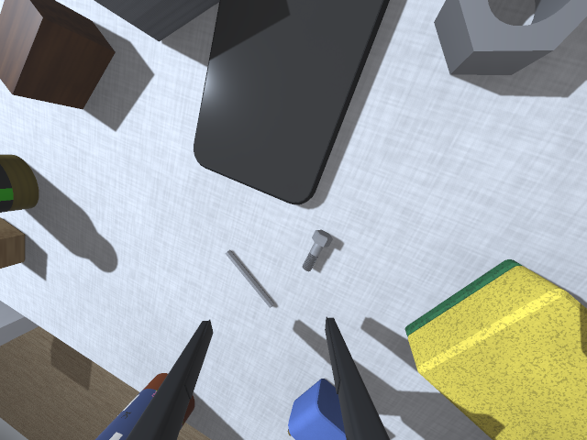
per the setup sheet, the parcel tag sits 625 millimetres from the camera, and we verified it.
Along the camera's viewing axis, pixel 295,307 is 142 millimetres out.
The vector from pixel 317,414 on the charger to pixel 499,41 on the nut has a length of 193 millimetres.
